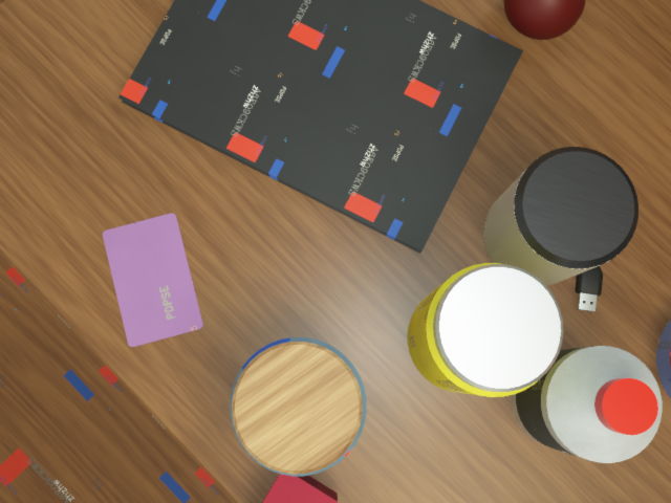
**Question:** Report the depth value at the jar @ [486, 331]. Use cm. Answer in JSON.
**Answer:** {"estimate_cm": 45.1}

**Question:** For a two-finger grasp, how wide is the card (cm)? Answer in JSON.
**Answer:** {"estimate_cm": 5.3}

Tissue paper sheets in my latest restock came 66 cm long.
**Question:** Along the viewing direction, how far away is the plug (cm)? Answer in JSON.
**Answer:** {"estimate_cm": 58.8}

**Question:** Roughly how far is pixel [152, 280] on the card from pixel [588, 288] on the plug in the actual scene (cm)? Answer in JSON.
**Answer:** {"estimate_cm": 30.7}

